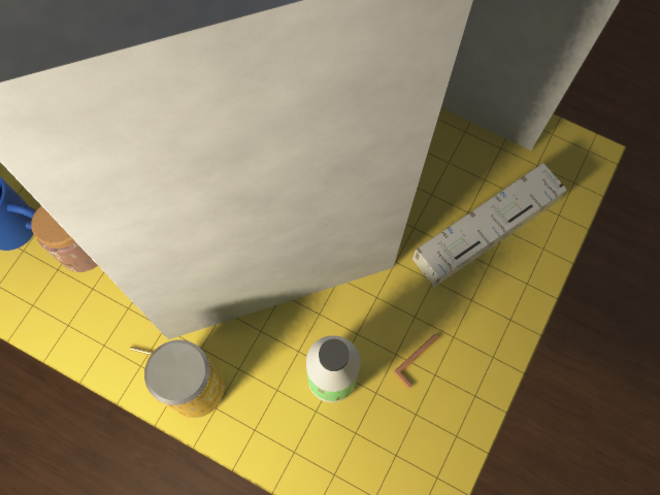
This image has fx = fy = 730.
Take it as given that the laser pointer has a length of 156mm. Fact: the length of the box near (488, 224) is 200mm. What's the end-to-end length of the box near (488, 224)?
200mm.

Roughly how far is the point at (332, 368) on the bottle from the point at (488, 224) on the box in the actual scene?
About 286mm.

